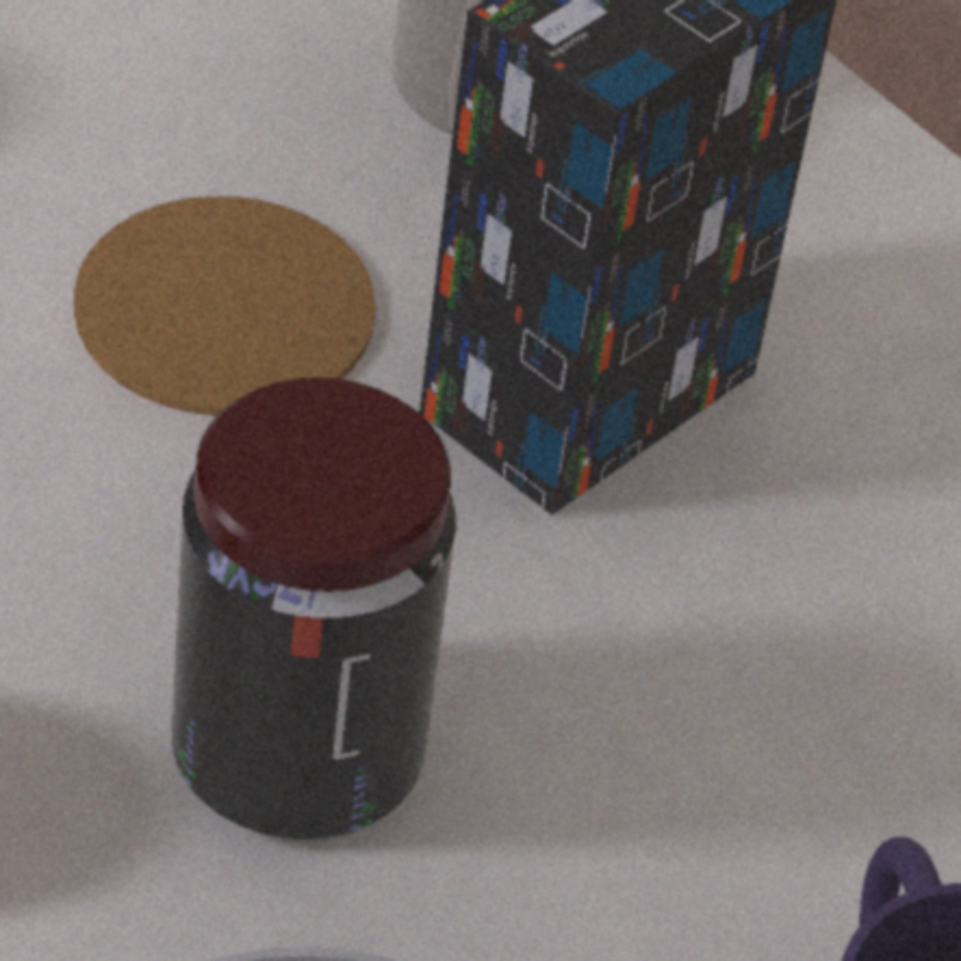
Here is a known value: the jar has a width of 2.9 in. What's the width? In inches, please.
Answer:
The answer is 2.9 in.
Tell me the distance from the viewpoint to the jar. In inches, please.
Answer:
39.1 in.
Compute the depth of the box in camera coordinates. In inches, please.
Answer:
The depth is 42.1 in.
